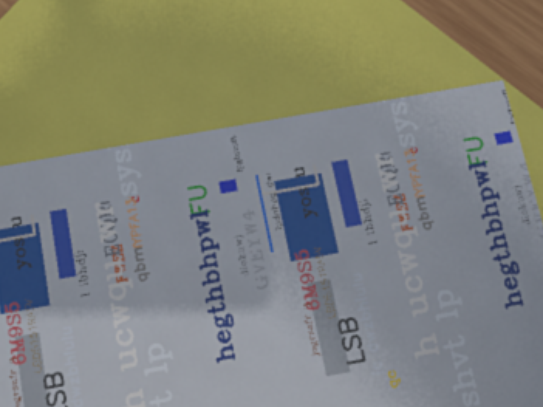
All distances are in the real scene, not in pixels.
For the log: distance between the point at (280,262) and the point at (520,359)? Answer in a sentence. I'd say 3.7 inches.
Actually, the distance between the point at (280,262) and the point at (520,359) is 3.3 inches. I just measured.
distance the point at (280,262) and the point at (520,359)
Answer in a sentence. I get 3.3 inches.
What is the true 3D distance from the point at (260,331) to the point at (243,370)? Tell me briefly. 0.5 inches
